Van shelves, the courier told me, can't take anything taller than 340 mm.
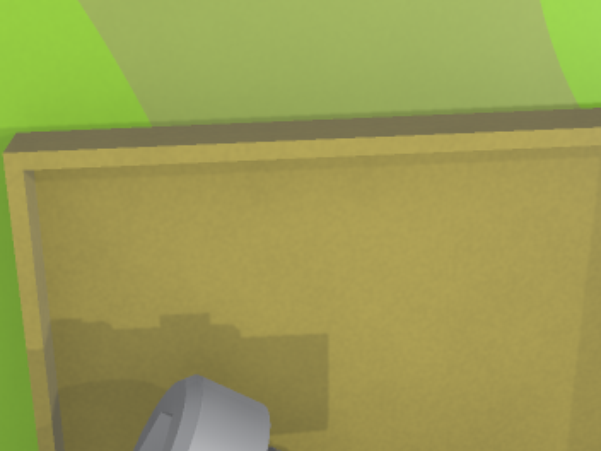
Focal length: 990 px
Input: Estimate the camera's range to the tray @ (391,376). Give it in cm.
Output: About 13.9 cm
